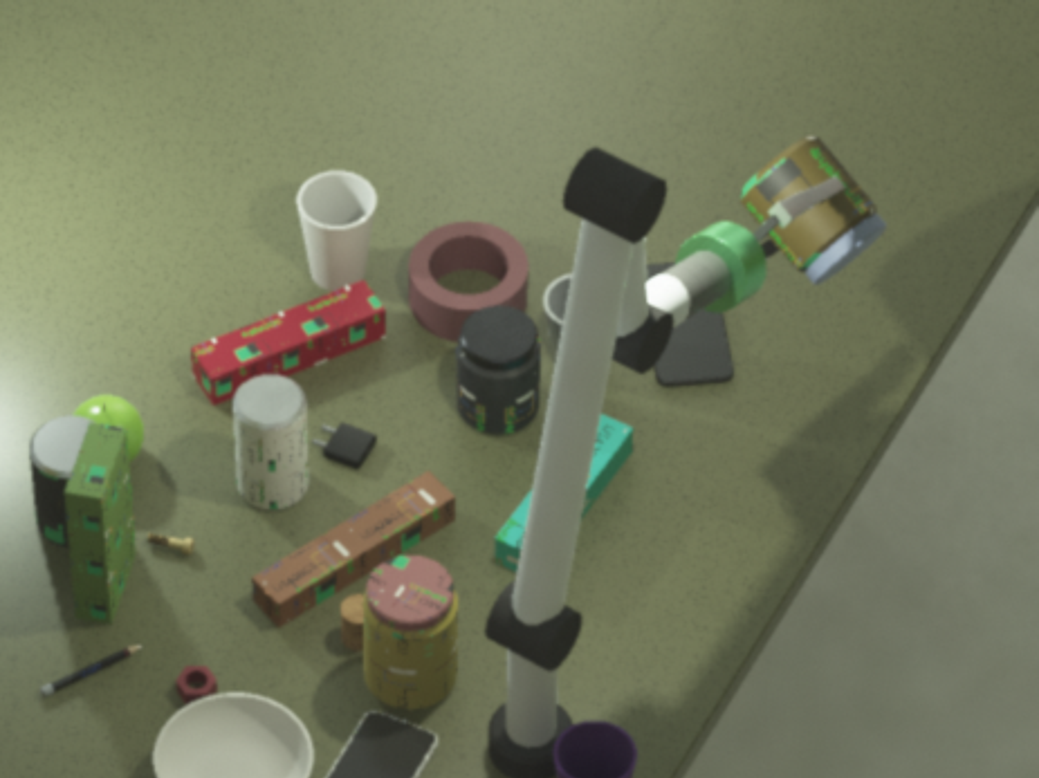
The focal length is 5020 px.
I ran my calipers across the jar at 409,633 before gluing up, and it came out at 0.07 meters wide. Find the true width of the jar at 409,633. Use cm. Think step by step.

Real size = 7.0 cm (from the question)
So the width is 7.0 cm.
